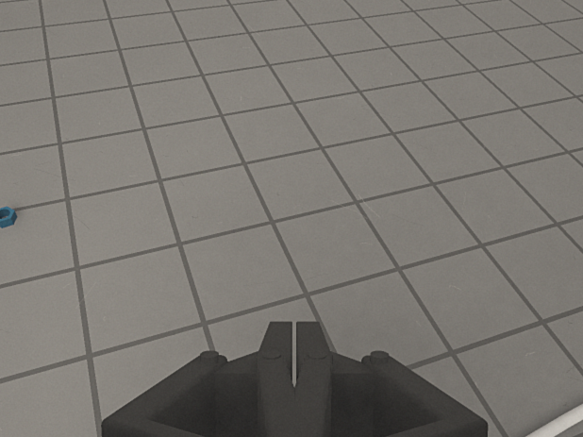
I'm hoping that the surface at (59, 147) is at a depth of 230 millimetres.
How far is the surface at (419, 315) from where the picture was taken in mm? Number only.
253
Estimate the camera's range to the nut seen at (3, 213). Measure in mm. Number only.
280
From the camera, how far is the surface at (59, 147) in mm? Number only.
321
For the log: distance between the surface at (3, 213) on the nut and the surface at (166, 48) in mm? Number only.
183
